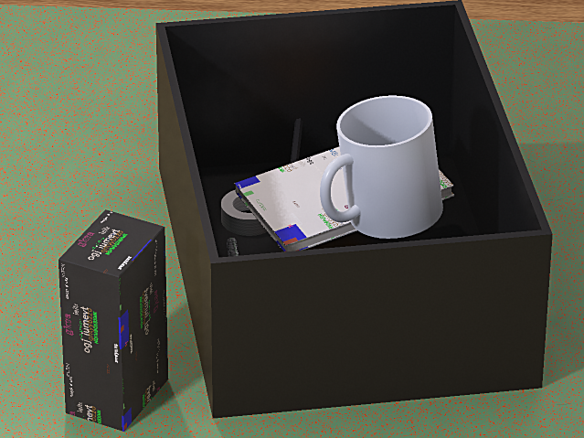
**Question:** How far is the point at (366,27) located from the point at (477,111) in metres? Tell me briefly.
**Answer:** About 0.15 metres.

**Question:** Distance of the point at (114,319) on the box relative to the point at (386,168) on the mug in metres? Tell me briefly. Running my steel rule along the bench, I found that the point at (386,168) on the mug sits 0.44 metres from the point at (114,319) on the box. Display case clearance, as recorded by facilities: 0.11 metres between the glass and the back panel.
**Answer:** Straight line: 0.44 metres.

